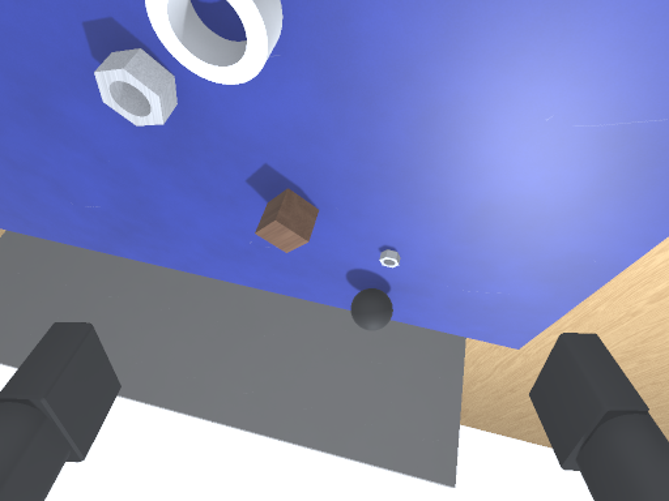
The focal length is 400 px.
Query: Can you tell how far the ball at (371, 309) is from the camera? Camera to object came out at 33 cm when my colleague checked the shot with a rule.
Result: The ball at (371, 309) sits 33 cm from the camera.
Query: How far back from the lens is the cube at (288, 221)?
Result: The distance from the camera to the cube at (288, 221) is 25.6 cm.
